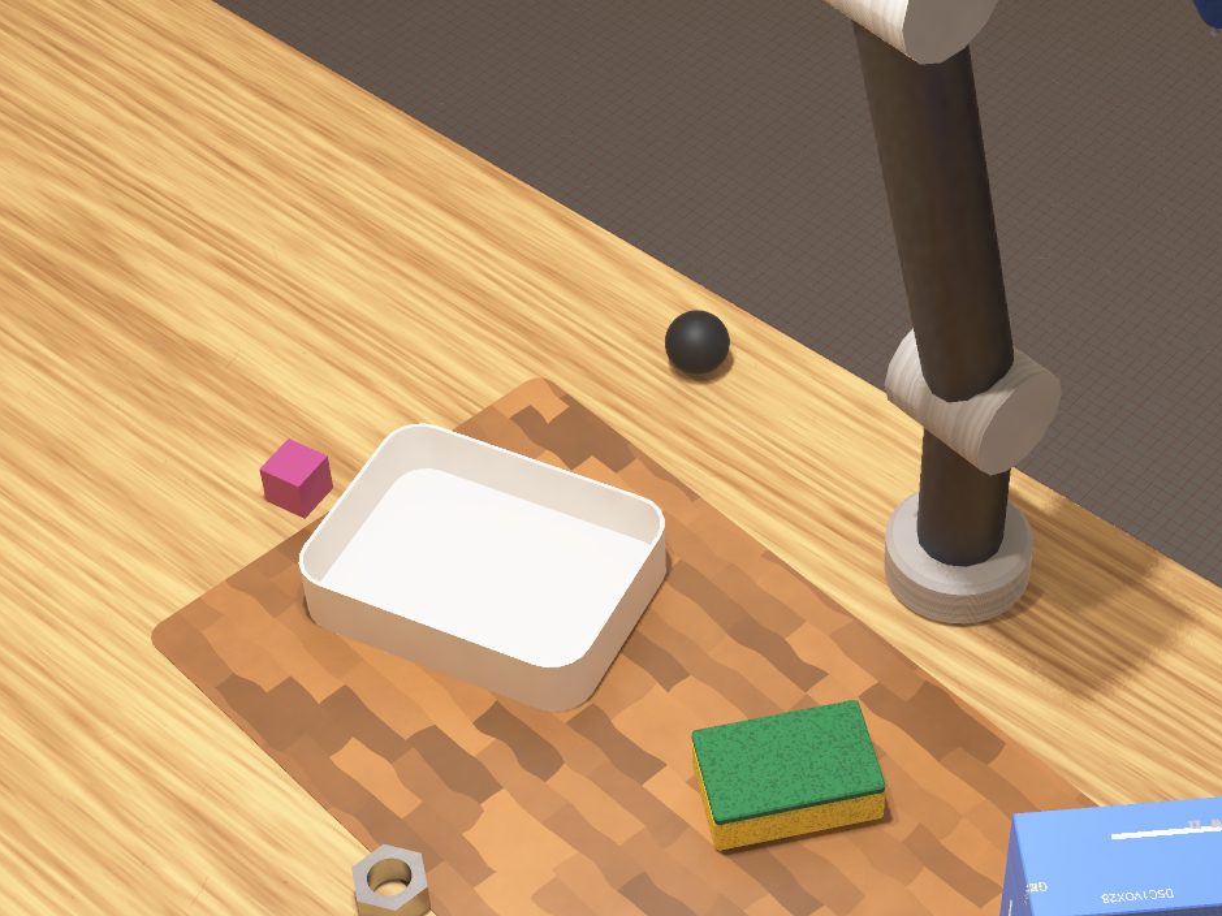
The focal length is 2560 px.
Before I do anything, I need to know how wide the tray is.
0.2 m
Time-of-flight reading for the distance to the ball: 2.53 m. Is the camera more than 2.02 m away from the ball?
yes
